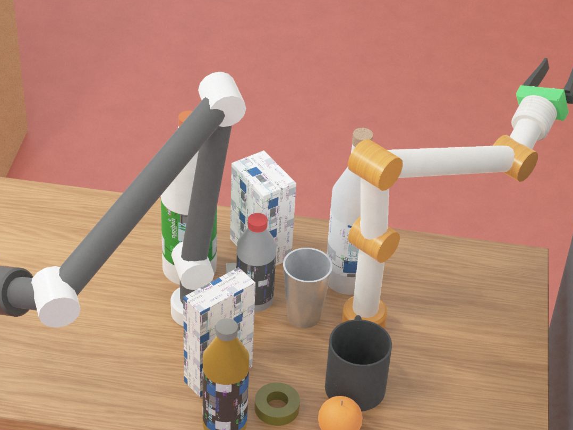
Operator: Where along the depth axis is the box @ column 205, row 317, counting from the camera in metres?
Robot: 1.87
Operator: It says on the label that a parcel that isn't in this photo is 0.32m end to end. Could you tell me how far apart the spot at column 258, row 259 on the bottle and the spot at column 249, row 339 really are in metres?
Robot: 0.13
